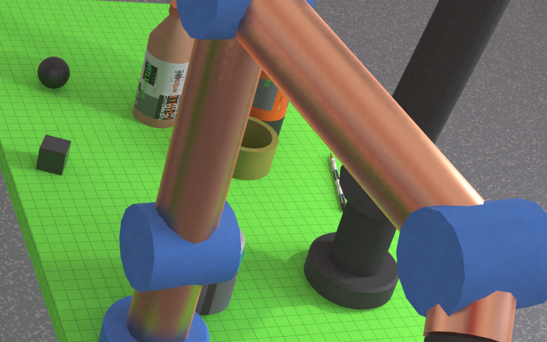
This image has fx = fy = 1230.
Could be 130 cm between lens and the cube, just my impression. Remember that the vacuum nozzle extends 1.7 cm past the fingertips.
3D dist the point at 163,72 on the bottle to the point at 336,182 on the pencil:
29 cm
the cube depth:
160 cm
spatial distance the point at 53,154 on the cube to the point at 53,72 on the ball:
20 cm
